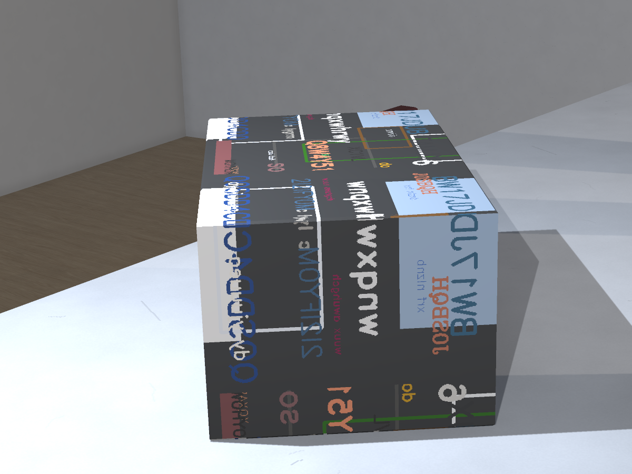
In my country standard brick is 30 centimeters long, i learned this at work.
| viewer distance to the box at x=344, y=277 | 40 centimeters |
